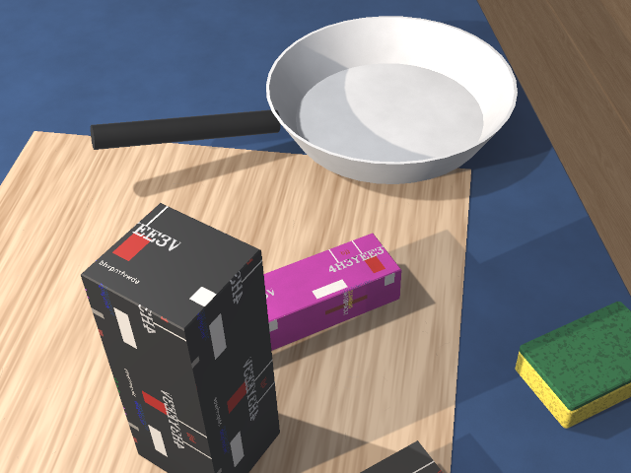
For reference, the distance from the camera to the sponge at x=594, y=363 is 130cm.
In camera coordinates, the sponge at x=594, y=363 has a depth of 130cm.
